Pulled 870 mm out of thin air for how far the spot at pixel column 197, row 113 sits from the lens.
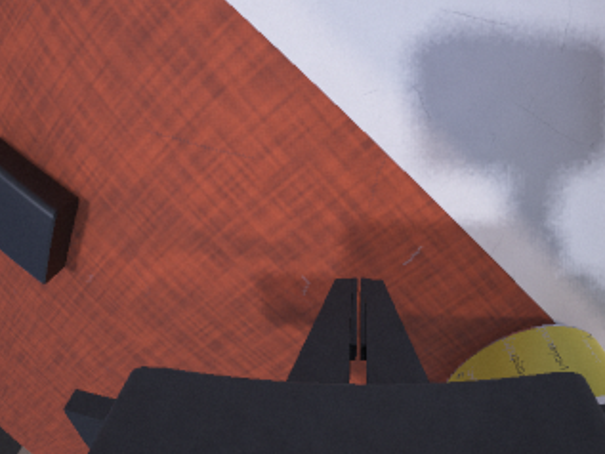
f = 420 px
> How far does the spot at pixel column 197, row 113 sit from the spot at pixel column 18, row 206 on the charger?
68 mm
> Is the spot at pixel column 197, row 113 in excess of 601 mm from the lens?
No
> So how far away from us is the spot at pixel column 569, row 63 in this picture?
86 mm
